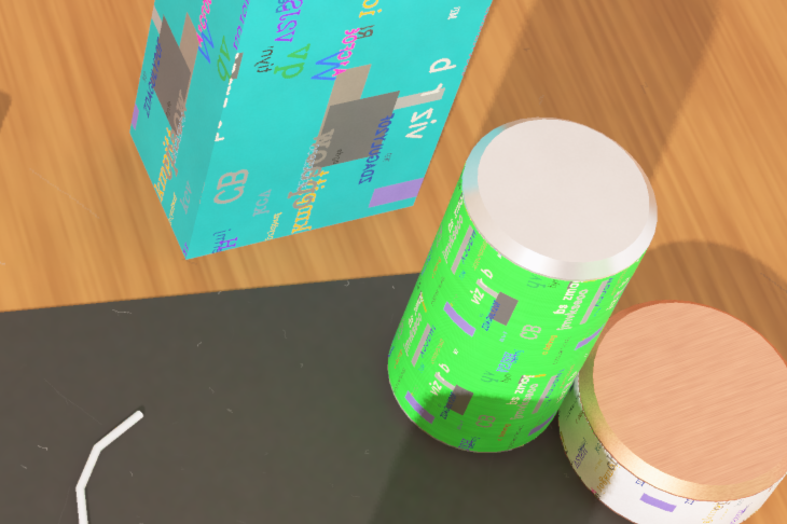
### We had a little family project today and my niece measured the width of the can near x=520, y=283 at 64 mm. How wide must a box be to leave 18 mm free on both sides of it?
It works out to 100 mm.

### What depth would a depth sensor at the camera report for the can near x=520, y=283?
715 mm.

